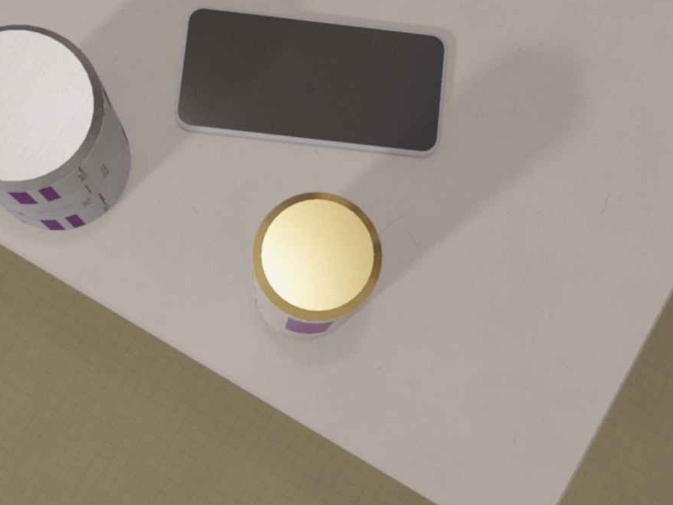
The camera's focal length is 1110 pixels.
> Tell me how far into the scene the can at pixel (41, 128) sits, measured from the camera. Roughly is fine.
47cm
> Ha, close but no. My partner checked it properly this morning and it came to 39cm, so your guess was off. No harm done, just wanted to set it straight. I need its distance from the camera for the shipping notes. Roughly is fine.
39cm
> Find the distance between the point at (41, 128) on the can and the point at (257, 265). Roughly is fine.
9cm
